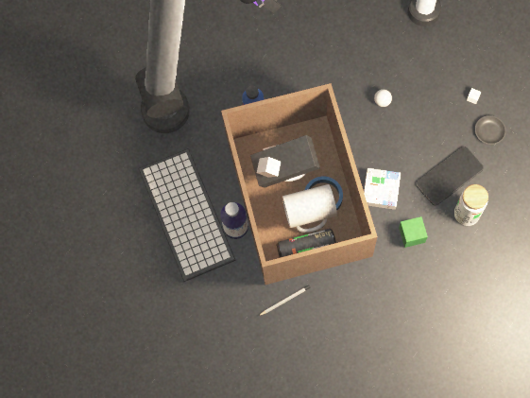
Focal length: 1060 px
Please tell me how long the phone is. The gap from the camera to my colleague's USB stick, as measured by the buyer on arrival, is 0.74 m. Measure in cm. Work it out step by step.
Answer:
Distance from the camera ≈ 253.8 cm
Edges: (424, 194), (474, 156)
Size in pixels = sqrt((474 - 424)^2 + (194 - 156)^2) = 63 px
Physical size = distance from the camera * size in pixels / focal length = 253.8 * 63 / 1060 = 15.1 cm
